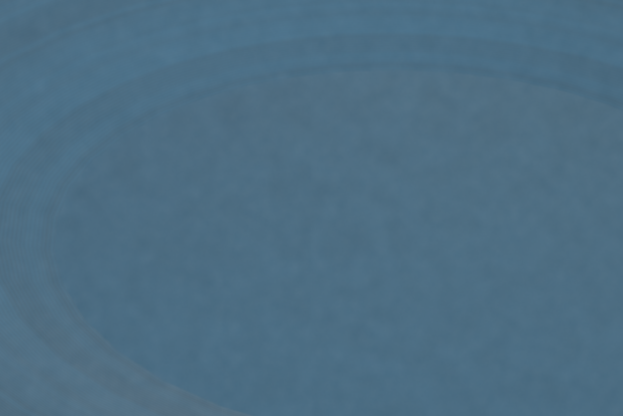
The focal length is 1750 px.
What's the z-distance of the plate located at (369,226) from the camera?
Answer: 13.2 inches
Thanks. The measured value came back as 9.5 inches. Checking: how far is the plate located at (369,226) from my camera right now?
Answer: 9.5 inches
